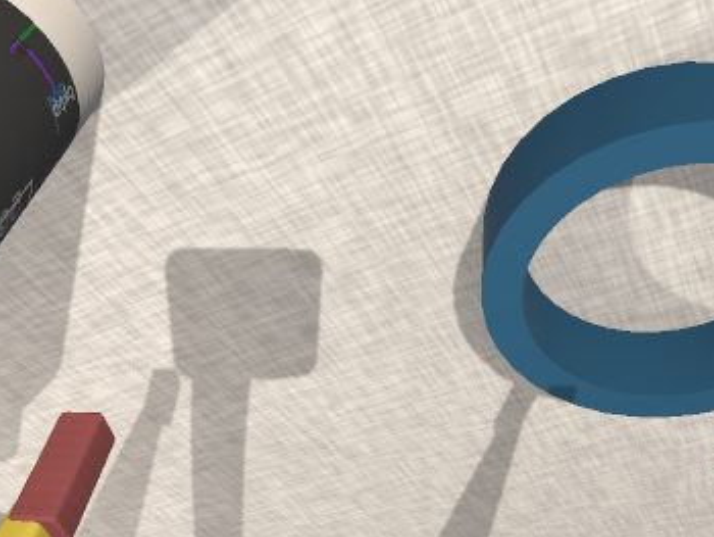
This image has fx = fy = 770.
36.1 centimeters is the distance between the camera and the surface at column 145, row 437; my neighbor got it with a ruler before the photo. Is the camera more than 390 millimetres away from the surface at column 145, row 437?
Nope.

